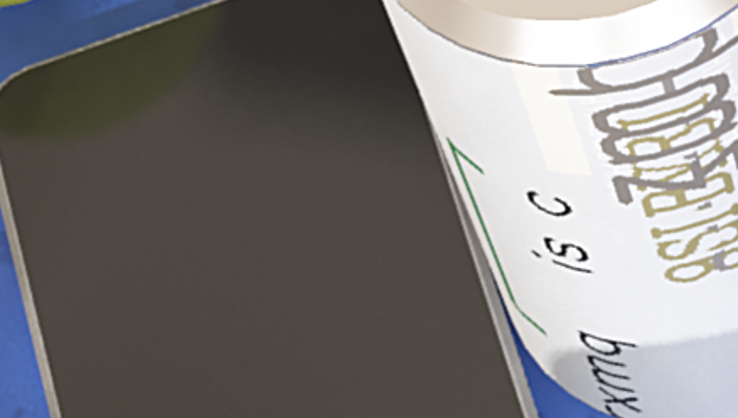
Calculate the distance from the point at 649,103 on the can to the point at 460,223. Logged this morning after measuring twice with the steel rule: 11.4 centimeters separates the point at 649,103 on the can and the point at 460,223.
11.4 centimeters
